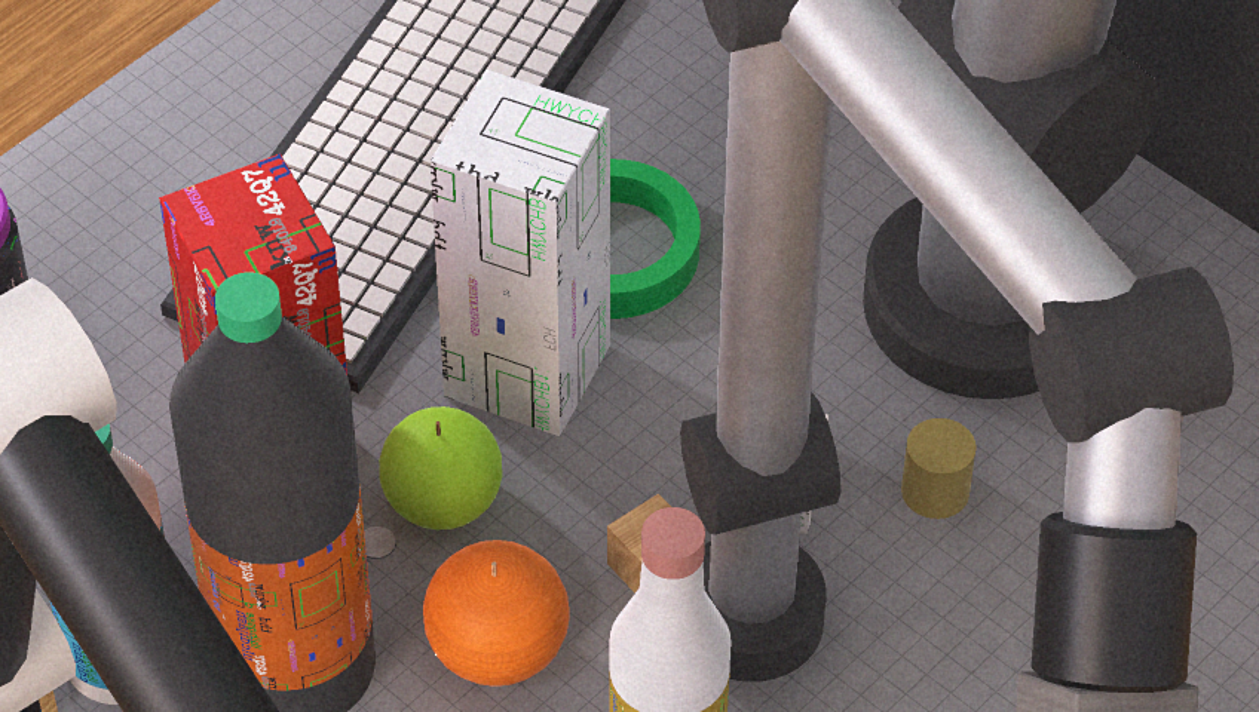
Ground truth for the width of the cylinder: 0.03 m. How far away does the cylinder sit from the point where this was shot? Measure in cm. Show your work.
Physical size = 3.0 cm, as given
Opposite edges: (904, 464), (972, 472)
Size in the image = sqrt((972 - 904)**2 + (472 - 464)**2) = 68 px
Focal length ~ 3450 px
Depth = focal length * physical size / size in the image = 3450 * 3.0 / 68 = 152.2 cm
